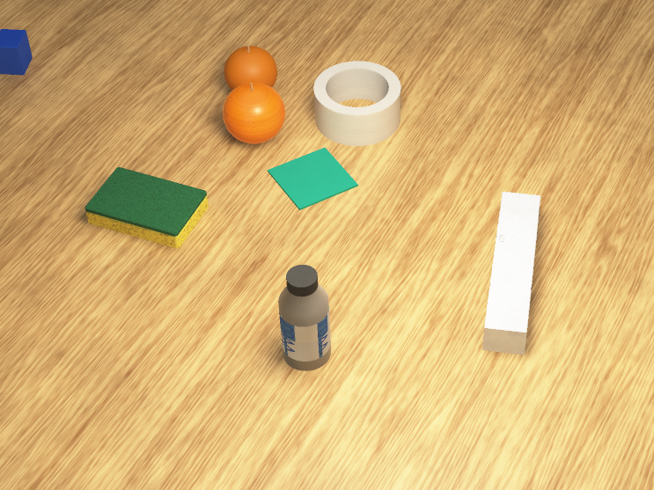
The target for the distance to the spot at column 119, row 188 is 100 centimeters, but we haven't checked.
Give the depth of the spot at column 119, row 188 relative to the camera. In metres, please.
1.44 meters.
